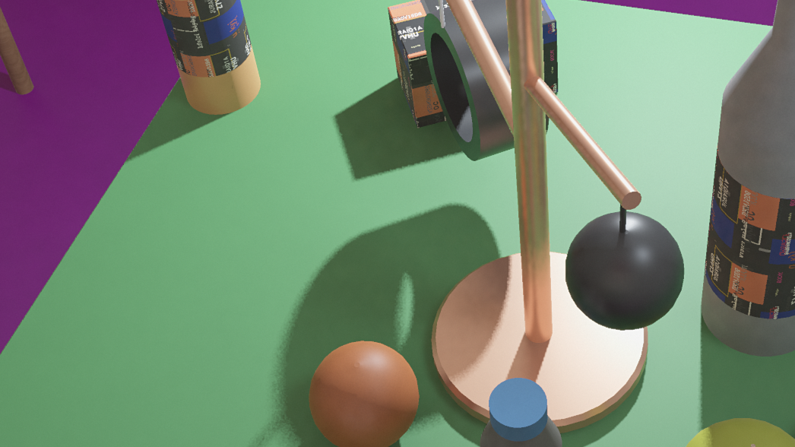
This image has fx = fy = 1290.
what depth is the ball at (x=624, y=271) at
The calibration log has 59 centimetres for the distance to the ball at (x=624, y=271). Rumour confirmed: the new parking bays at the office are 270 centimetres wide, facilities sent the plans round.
59 centimetres
